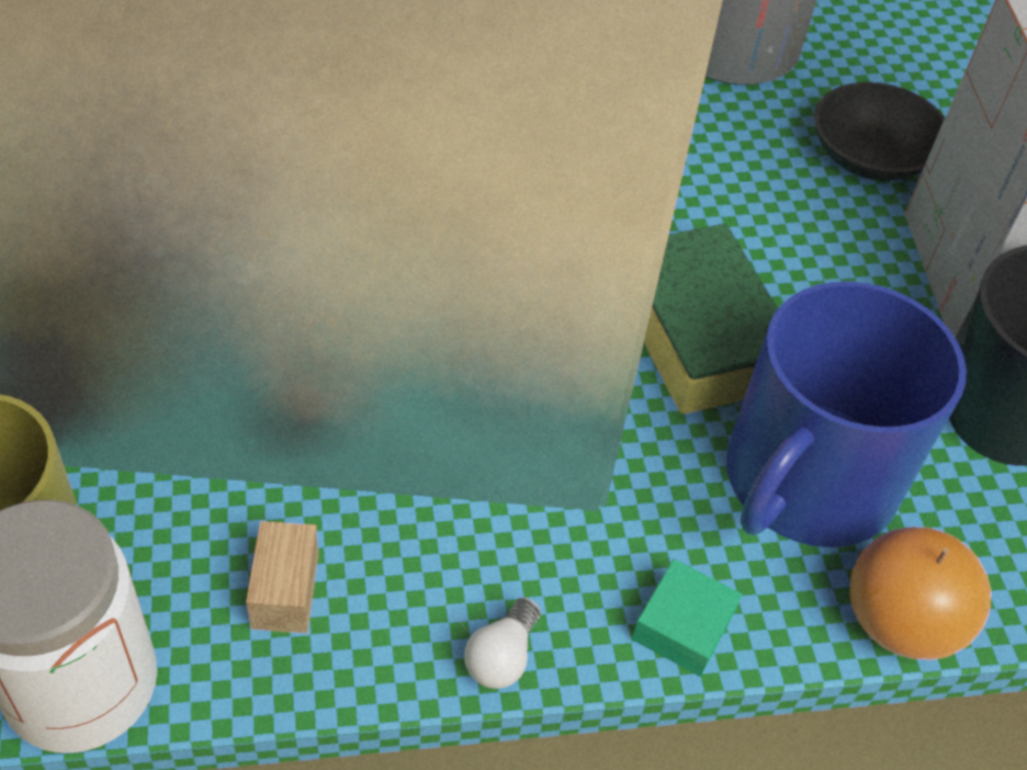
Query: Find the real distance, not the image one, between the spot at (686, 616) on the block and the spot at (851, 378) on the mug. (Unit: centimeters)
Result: The spot at (686, 616) on the block and the spot at (851, 378) on the mug are 16.9 cm apart.
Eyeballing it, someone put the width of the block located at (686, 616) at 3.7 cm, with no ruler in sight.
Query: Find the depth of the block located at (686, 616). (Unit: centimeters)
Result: The block located at (686, 616) is at a depth of 62 cm.
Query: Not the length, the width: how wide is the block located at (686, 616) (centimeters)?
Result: The block located at (686, 616) measures 3.6 cm across.
